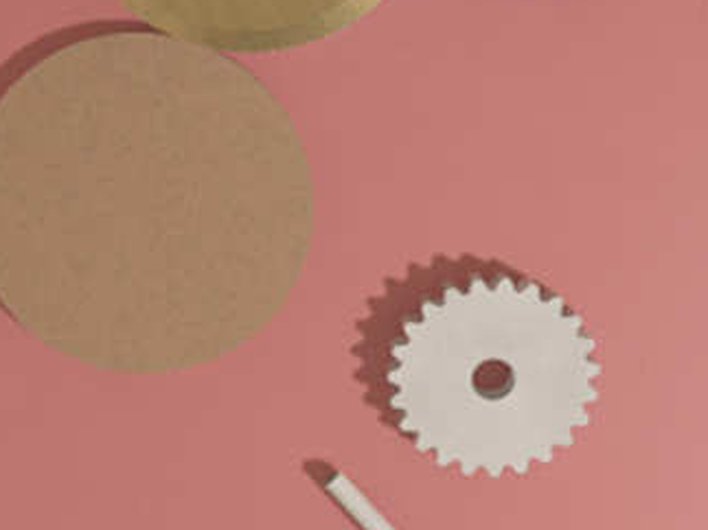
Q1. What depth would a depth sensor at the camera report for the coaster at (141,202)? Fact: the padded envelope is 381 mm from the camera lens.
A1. 354 mm

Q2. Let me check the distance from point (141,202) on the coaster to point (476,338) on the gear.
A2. 96 mm

